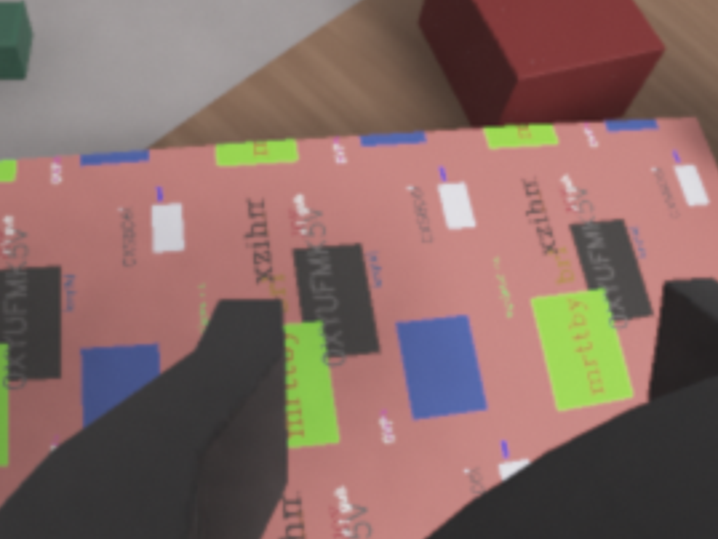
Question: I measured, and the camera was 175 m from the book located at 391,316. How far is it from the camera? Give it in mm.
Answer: 175 m can't be right. It looks like about 175 mm.

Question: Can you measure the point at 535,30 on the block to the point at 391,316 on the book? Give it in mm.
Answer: 94 mm

